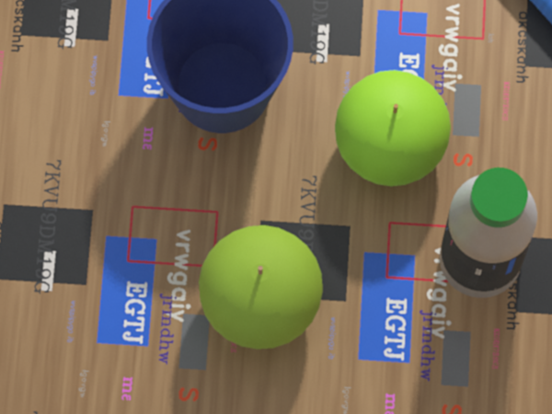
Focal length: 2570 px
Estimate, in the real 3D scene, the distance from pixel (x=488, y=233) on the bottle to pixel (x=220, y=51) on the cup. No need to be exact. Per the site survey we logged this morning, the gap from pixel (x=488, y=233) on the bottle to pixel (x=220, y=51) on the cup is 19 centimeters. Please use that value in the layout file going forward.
19 centimeters, going by the figure you gave.
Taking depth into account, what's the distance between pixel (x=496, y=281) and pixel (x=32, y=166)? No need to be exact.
Straight line: 23 centimeters.
